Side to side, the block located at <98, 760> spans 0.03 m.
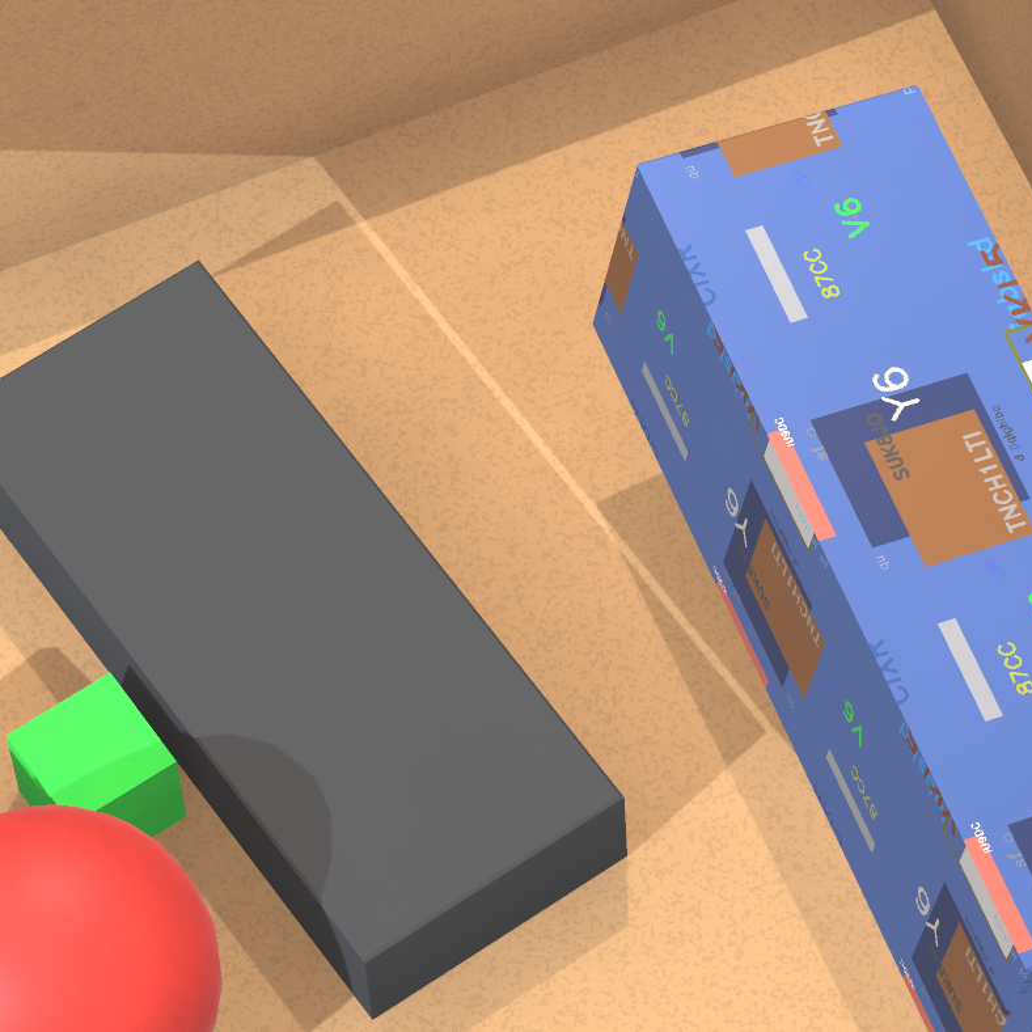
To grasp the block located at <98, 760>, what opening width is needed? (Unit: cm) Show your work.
Actual size = 3.0 cm (your figure)
So the width is 3.0 cm.
